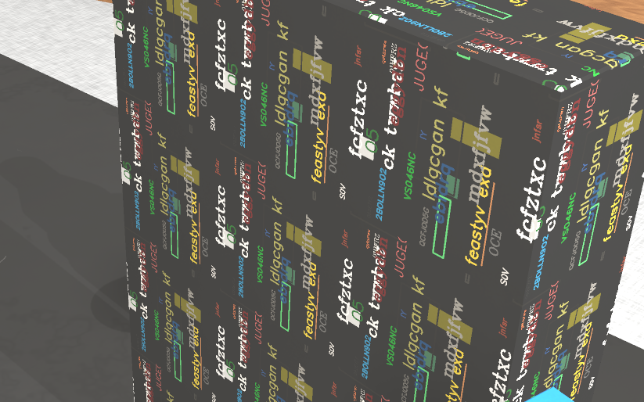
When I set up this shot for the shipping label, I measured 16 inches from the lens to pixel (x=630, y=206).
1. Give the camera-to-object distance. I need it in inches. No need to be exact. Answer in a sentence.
The camera is 16 inches from pixel (x=630, y=206).
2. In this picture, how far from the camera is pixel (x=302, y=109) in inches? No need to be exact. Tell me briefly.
17 inches from the camera.
